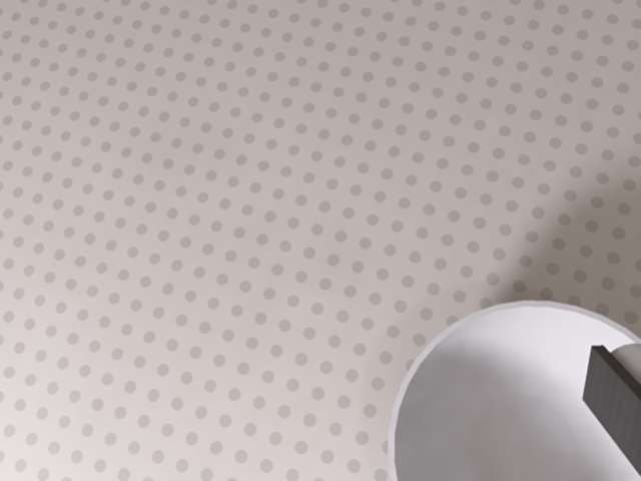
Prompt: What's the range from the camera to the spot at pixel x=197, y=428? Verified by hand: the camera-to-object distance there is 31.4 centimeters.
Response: 31.4 centimeters

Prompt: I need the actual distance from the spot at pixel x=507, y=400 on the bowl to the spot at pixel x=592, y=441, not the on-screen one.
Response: 4.1 centimeters

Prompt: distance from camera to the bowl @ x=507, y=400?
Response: 29.7 centimeters

